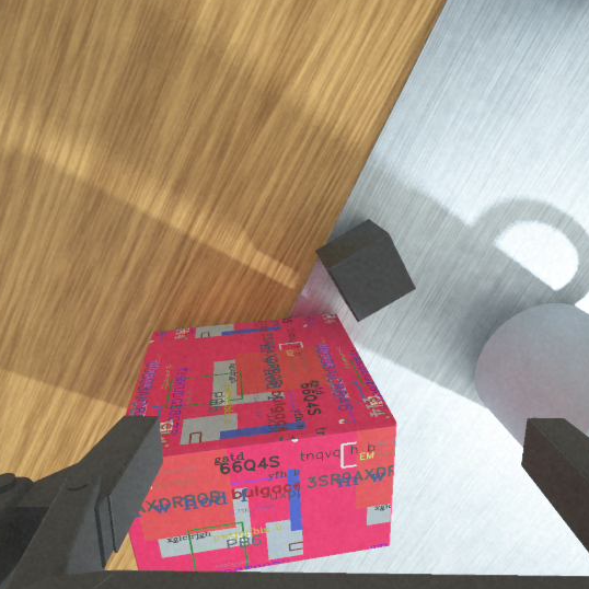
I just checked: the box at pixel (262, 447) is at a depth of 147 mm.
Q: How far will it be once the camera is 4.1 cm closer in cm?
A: 10.6
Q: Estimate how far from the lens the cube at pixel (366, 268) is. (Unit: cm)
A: 19.6
